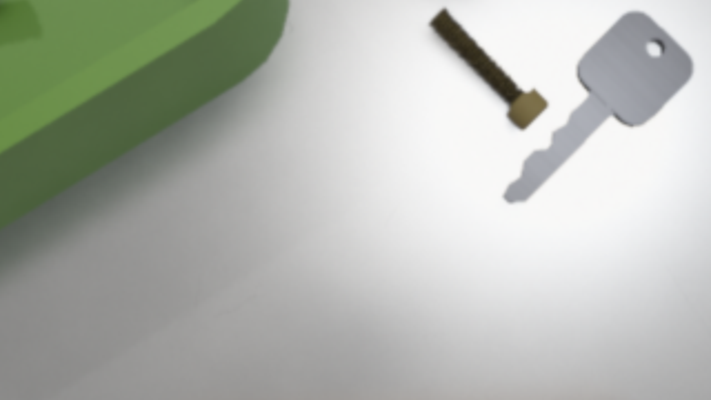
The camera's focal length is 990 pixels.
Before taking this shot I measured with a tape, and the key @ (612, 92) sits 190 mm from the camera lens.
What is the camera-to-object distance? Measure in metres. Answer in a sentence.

The key @ (612, 92) sits 0.19 m from the camera.

